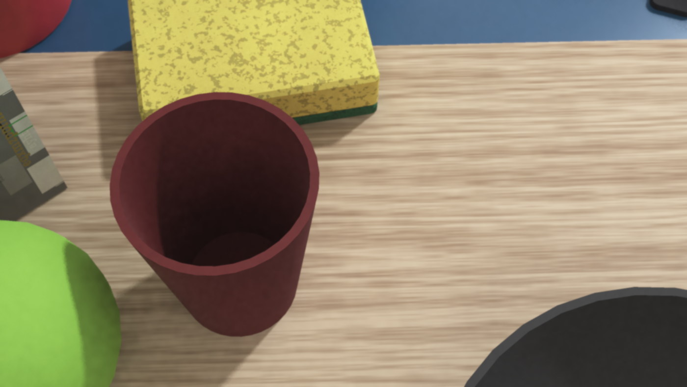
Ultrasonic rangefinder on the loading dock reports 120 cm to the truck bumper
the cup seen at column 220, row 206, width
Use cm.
6.5
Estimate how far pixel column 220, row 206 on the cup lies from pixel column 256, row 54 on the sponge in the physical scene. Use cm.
7.2
